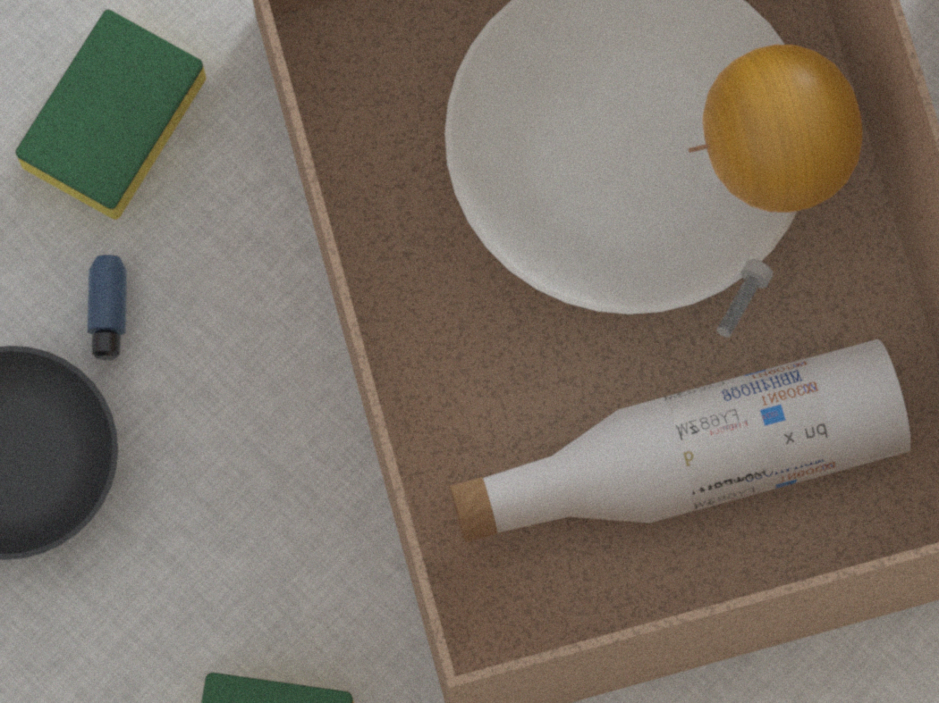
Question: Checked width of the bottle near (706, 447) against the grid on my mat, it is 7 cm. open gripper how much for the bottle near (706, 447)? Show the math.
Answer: True size = 7.0 cm (as stated)
Answer: 7.0 cm
